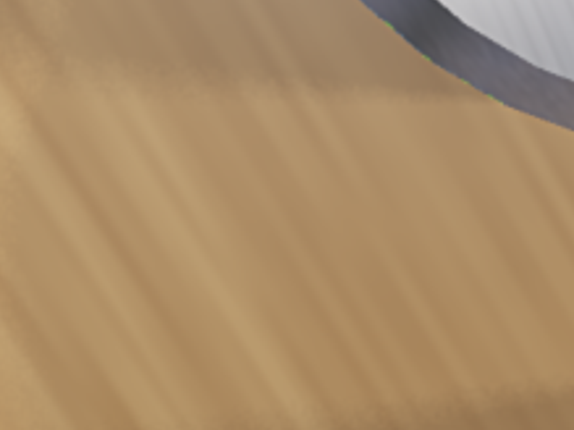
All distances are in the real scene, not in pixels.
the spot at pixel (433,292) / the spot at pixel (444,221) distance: 0.8 cm
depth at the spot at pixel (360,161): 14.6 cm
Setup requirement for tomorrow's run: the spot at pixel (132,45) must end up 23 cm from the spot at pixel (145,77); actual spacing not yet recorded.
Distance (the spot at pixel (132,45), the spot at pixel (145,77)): 0.3 cm
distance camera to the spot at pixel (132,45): 14.4 cm
